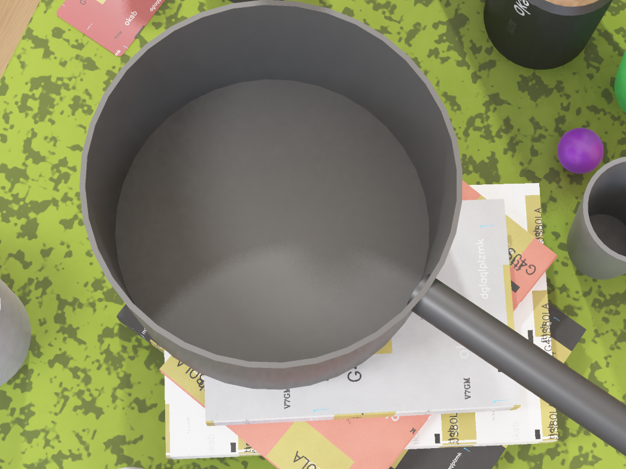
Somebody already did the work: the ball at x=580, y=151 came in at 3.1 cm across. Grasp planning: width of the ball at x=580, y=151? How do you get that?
Real size ~ 3.1 cm (your figure)
There's nothing to calculate: the width is 3.1 cm.
